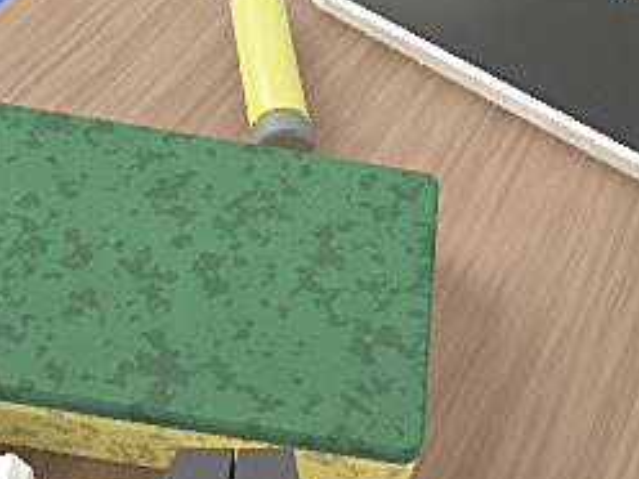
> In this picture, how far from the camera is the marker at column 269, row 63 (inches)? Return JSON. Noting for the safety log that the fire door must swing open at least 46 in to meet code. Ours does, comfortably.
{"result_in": 10}
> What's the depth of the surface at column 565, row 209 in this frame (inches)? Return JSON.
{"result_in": 10}
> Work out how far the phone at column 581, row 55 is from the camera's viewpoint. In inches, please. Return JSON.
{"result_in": 11}
